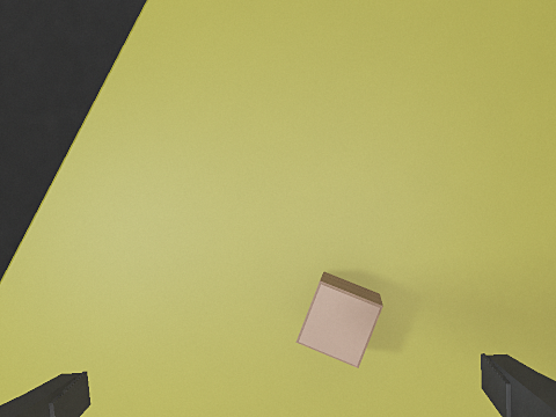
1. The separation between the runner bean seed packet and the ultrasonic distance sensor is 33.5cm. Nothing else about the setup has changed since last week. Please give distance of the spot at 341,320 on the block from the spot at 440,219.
6.7cm
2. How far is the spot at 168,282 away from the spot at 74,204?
6.1cm
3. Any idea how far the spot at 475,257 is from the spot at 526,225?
2.7cm
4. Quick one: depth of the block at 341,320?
19.7cm
